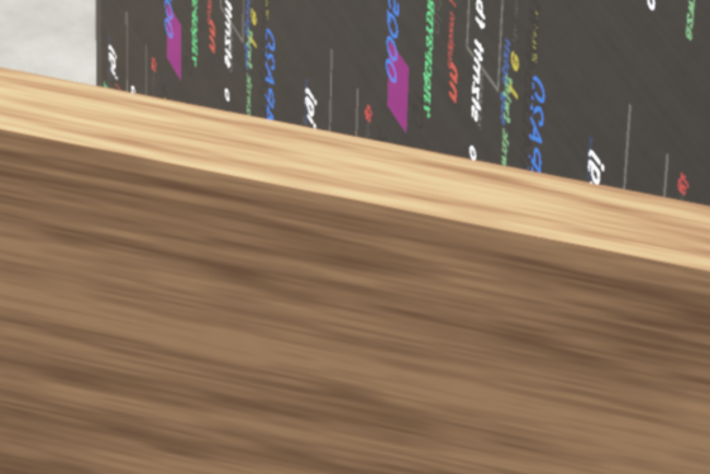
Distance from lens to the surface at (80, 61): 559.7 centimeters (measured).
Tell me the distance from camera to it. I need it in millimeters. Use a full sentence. The distance between the lens and the surface at (80, 61) is 5597 millimeters.
